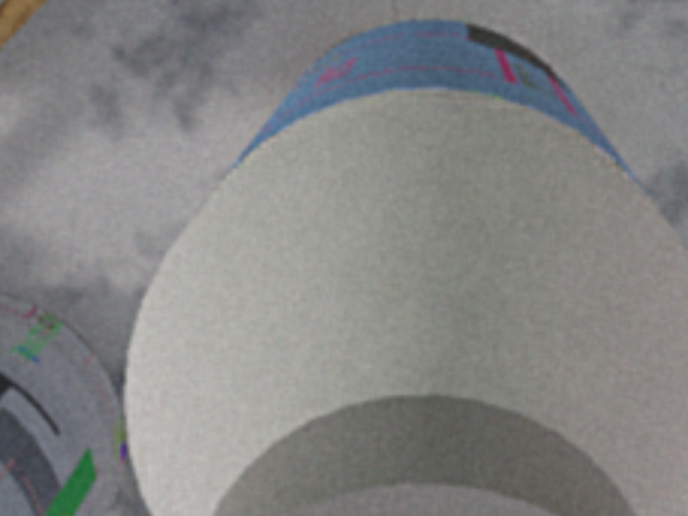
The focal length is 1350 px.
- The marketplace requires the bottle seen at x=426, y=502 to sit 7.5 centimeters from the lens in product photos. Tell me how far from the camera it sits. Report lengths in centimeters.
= 7
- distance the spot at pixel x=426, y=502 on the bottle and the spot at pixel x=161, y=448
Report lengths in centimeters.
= 4.3
